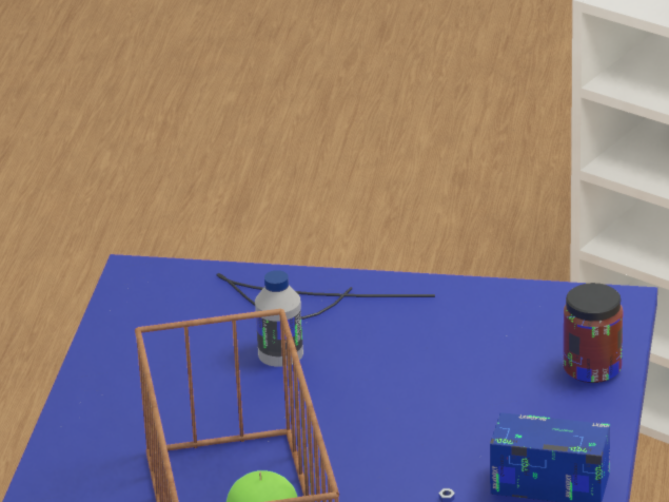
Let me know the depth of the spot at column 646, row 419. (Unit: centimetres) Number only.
505

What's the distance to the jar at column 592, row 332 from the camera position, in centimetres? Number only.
350

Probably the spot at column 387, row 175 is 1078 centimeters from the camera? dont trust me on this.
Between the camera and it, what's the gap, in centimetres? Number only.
582

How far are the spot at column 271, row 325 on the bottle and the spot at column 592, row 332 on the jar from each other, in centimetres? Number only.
40

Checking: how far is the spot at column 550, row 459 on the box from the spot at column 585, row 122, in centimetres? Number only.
157

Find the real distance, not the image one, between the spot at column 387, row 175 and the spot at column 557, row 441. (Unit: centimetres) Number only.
253

